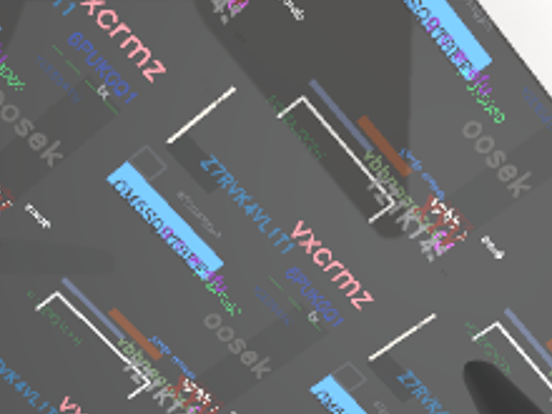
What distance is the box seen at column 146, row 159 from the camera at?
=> 158 mm
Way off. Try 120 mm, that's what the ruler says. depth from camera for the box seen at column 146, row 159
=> 120 mm
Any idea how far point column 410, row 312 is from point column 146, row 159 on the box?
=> 48 mm
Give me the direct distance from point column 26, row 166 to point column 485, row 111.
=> 67 mm
